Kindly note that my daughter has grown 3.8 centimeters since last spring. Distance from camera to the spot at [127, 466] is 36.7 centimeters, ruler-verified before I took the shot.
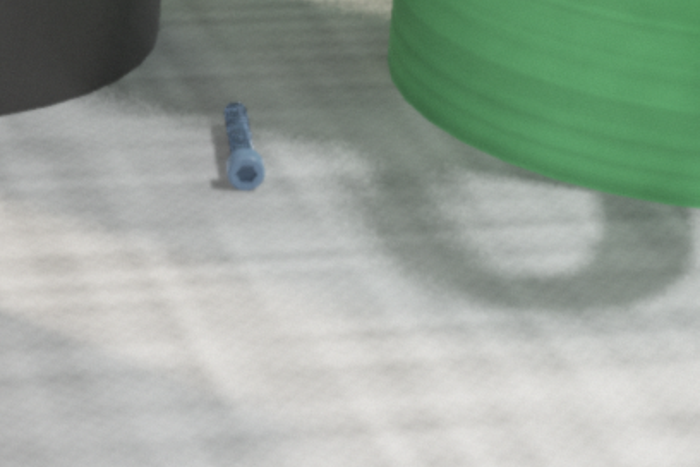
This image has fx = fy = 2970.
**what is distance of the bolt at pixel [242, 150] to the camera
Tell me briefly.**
The range from the camera to the bolt at pixel [242, 150] is 44.7 centimeters.

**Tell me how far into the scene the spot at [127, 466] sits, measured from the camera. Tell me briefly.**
The distance from the camera to the spot at [127, 466] is 36.7 centimeters.

